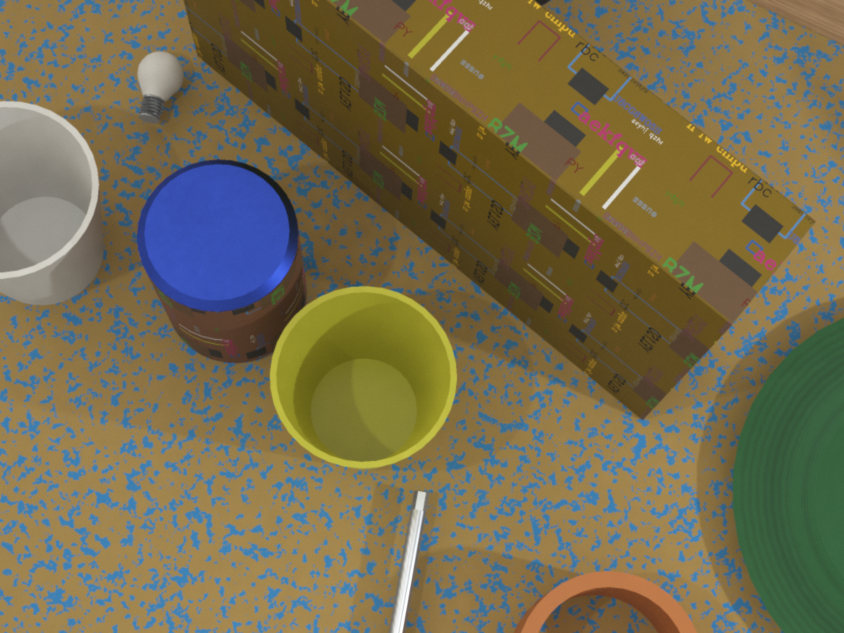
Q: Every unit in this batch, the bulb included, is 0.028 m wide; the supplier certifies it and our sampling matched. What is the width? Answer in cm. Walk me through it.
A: Physical size = 2.8 cm (given)
So the width is 2.8 cm.
